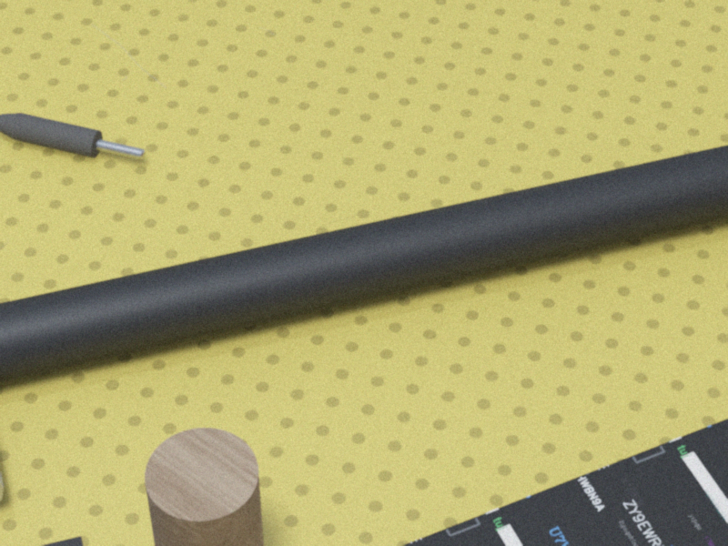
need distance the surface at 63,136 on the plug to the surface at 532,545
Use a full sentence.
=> The distance from the surface at 63,136 on the plug to the surface at 532,545 is 23.4 centimeters.
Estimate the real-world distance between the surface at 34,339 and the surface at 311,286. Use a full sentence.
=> Measured point to point, the surface at 34,339 and the surface at 311,286 are 8.9 centimeters apart.
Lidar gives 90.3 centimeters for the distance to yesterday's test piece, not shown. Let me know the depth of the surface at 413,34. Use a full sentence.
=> The camera sees the surface at 413,34 at a depth of 70.3 centimeters.
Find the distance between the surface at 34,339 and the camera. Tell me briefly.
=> The surface at 34,339 sits 57.7 centimeters from the camera.
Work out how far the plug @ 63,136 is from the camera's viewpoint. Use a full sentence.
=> The z-distance from the camera to the plug @ 63,136 is 65.4 centimeters.
